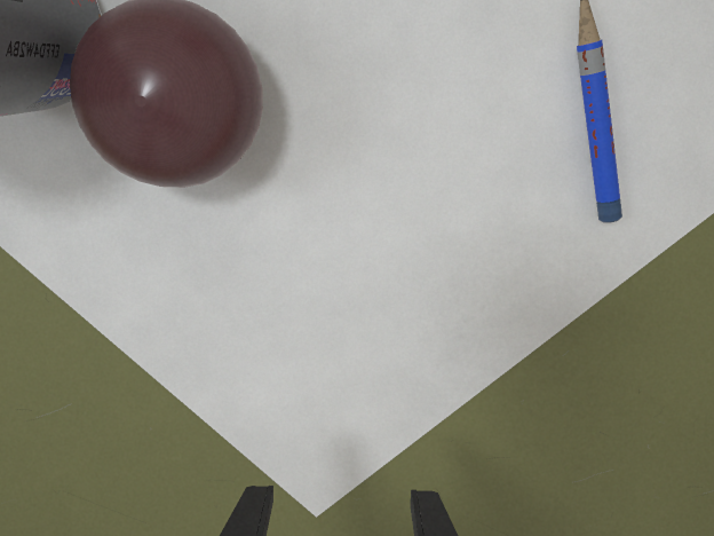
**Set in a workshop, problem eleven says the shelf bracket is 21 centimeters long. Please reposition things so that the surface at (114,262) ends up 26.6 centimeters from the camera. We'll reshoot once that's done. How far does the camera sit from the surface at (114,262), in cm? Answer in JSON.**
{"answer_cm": 27.5}

